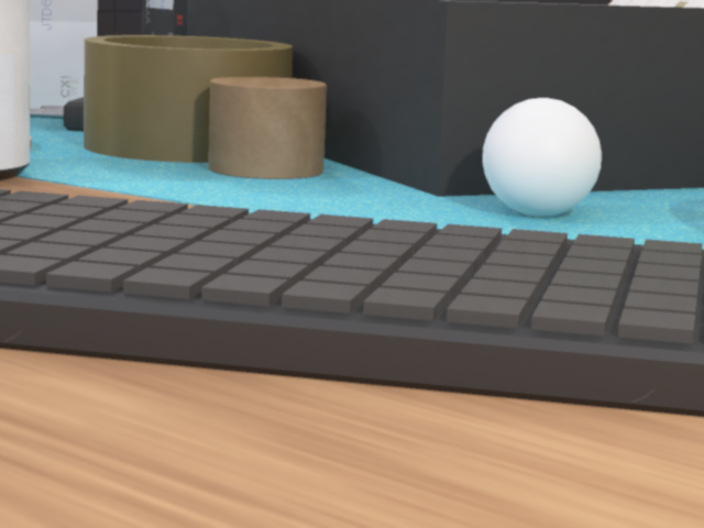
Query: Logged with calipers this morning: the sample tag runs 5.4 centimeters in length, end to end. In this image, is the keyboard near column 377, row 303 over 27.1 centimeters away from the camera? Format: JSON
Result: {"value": true}
